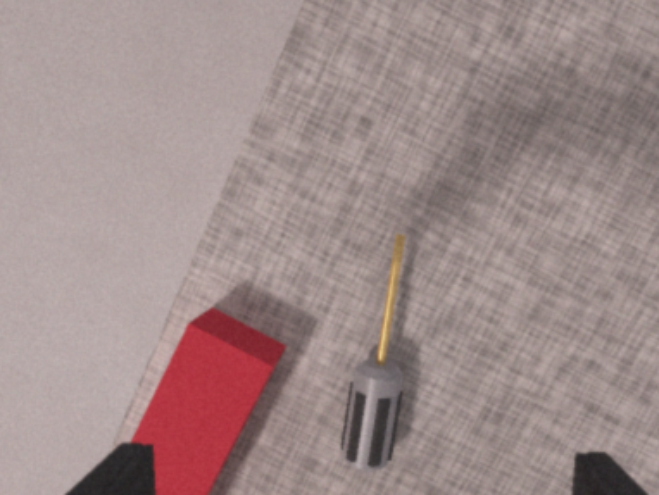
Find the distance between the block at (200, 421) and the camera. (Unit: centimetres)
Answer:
Looks like 20.1 centimeters.
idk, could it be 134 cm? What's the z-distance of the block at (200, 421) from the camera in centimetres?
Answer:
About 20.1 centimeters from the camera.
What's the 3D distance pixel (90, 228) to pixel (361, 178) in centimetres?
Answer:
Looks like 110.6 centimeters.
